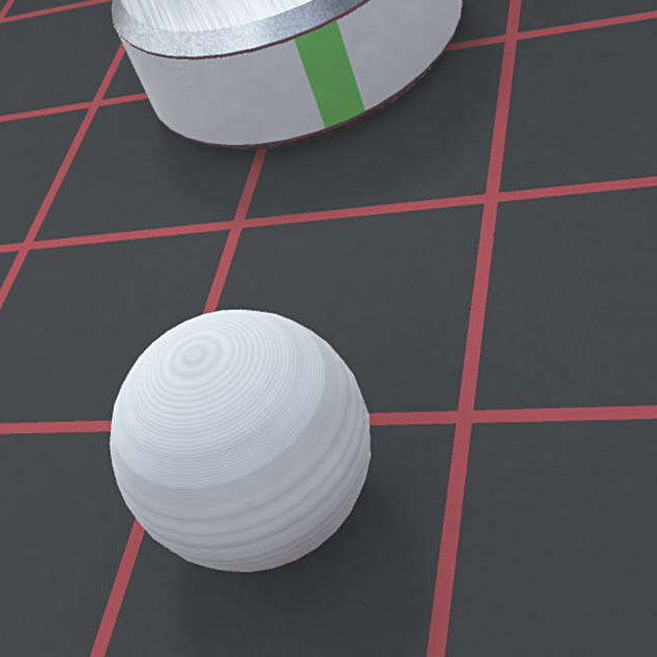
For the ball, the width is 1.6 inches.
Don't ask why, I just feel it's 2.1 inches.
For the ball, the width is 1.6 inches.
